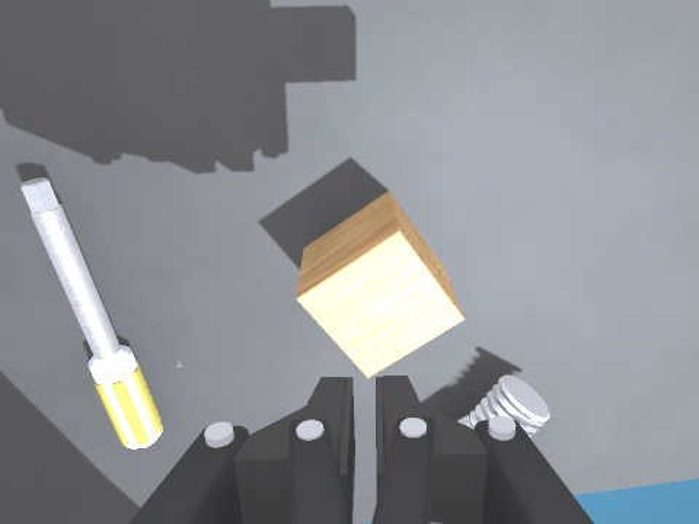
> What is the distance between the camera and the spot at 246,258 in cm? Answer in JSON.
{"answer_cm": 21.5}
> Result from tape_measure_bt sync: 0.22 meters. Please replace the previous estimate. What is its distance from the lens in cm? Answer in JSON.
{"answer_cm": 22}
